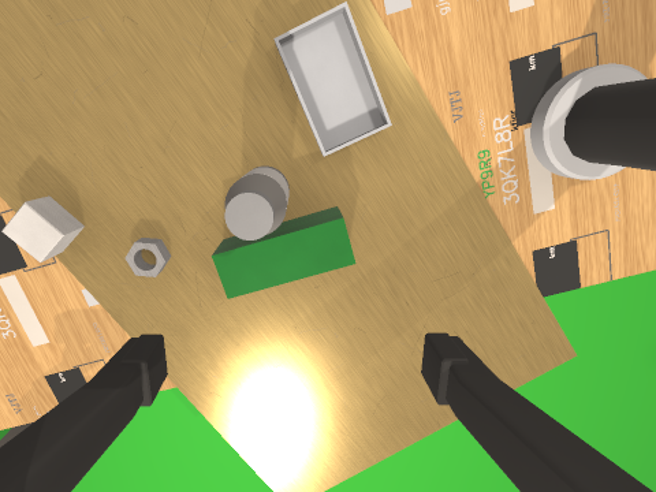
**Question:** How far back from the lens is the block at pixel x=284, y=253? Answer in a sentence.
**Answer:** The depth of the block at pixel x=284, y=253 is 308 mm.

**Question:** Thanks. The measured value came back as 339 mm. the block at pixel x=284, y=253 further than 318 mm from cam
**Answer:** Yes

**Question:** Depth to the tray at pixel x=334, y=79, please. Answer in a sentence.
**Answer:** The camera is separated from the tray at pixel x=334, y=79 by 351 mm.

